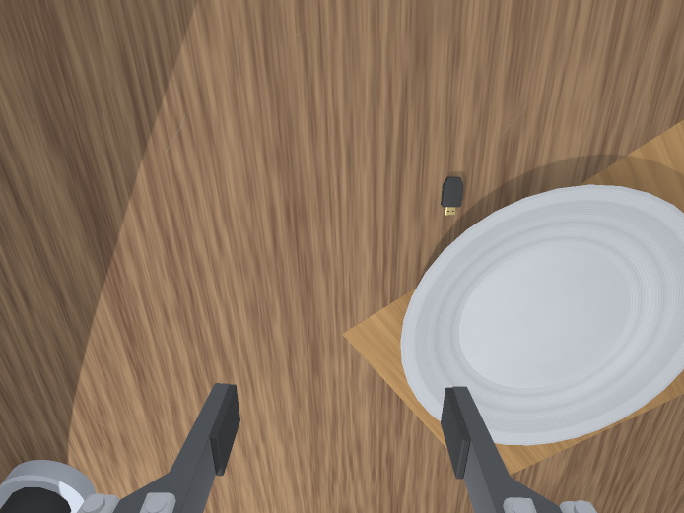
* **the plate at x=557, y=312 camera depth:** 13.7 in
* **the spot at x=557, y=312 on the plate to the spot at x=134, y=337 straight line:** 14.8 in
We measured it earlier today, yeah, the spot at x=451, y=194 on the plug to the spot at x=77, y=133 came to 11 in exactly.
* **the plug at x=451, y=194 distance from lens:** 11.9 in
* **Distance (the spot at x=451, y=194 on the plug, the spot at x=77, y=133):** 11 in
